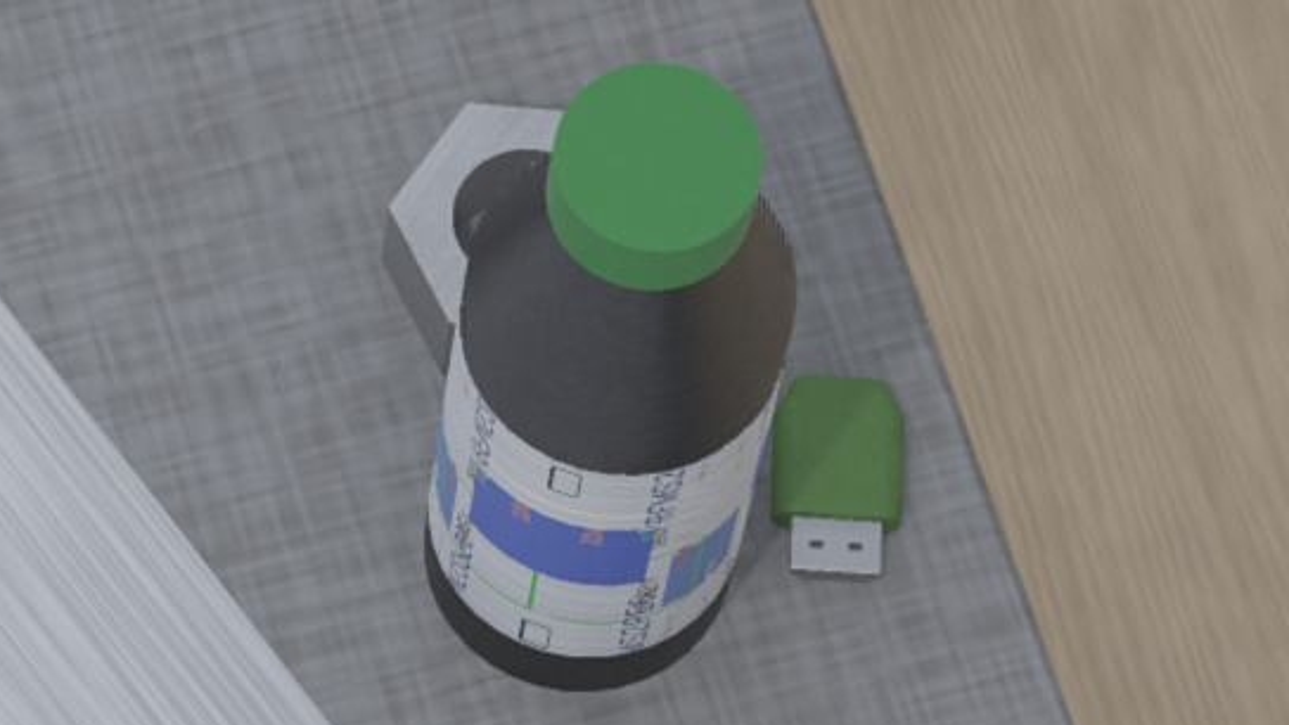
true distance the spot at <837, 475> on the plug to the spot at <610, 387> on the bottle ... 0.11 metres
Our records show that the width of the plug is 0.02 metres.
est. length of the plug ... 0.03 metres
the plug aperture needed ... 0.02 metres
